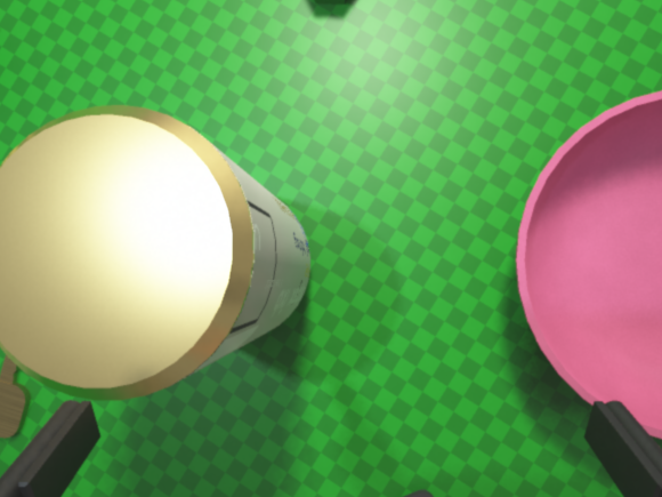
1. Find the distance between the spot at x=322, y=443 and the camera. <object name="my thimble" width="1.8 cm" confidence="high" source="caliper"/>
20.5 cm
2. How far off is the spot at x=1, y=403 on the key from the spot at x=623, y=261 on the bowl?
30.6 cm
